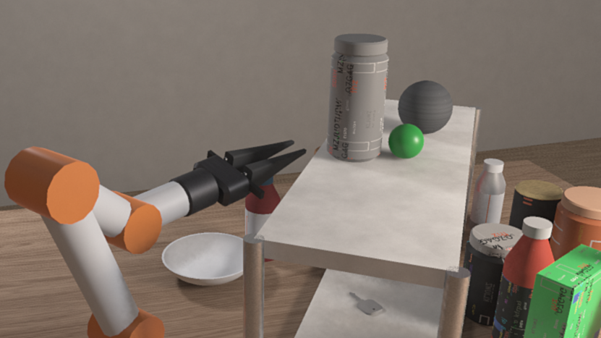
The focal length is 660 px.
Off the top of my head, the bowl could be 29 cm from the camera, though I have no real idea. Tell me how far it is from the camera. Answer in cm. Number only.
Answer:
98.8
